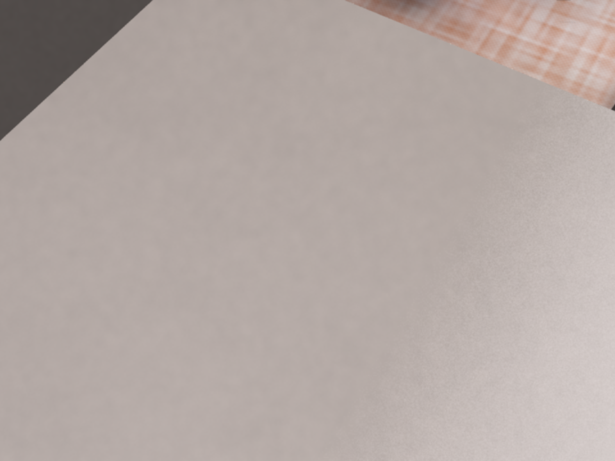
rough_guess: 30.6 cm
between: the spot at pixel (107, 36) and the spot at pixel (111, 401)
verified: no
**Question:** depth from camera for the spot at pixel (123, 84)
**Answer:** Approx. 27 cm

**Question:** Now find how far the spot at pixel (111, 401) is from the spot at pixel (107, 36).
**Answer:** Approx. 47.1 cm

